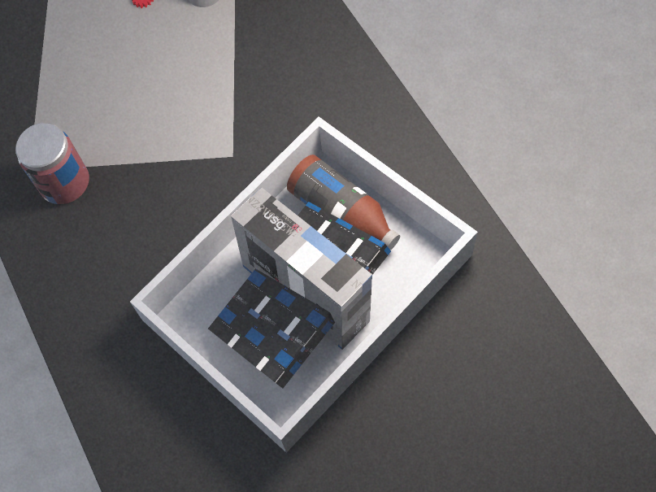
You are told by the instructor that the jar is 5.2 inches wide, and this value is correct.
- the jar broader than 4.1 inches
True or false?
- True
